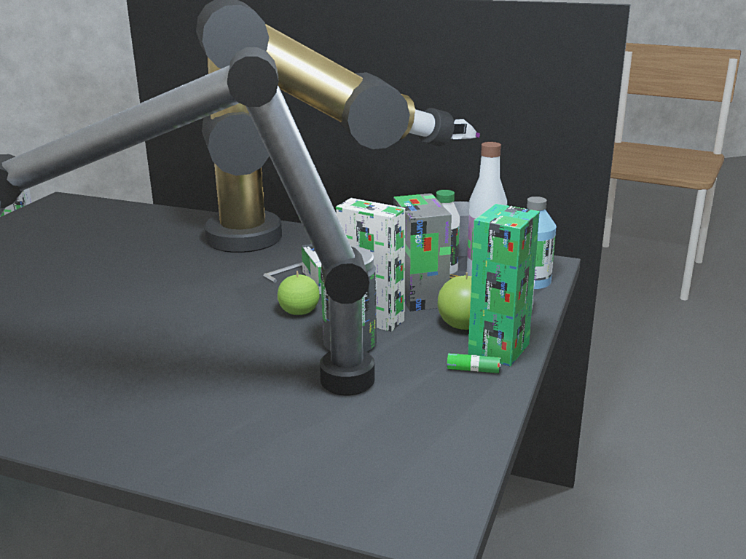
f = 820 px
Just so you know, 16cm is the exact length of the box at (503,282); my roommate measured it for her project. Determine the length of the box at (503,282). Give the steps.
Actual size ~ 16.0 cm (given)
No estimate is needed, so the answer is 16.0 cm.
